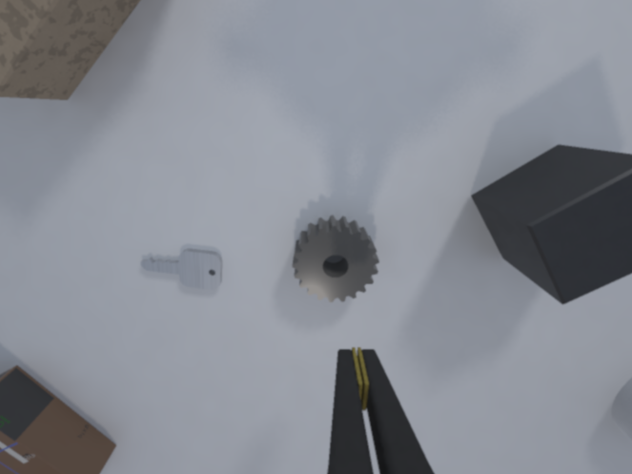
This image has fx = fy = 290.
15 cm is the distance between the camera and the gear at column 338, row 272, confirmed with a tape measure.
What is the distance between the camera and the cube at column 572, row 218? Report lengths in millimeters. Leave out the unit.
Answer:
106
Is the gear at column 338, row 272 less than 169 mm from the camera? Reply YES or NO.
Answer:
YES
